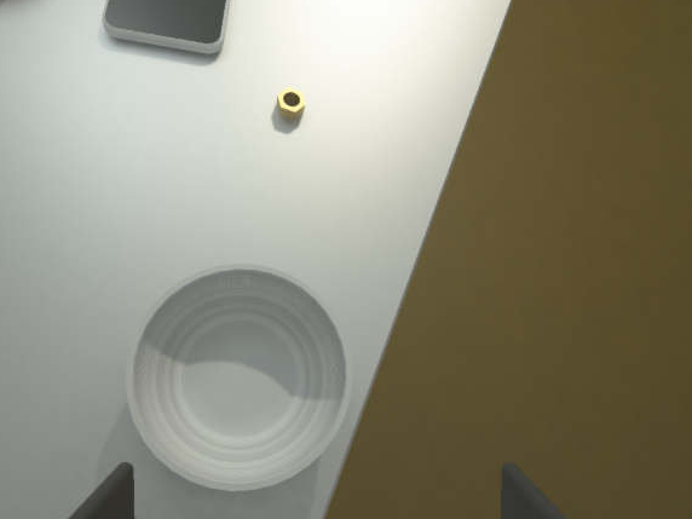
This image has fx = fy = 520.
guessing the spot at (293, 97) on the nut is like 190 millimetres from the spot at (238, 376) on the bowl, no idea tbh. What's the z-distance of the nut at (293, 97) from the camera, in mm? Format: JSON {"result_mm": 331}
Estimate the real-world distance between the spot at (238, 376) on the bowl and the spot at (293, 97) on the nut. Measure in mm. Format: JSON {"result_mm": 178}
